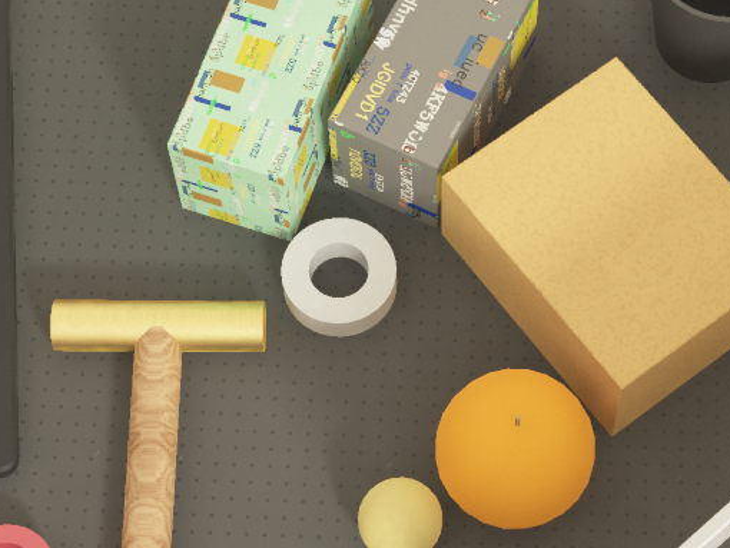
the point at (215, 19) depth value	129.1cm
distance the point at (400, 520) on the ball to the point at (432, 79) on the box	23.2cm
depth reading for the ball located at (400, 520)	112.7cm
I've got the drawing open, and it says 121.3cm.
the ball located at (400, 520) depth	121.3cm
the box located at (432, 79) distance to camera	127.6cm
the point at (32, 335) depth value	131cm
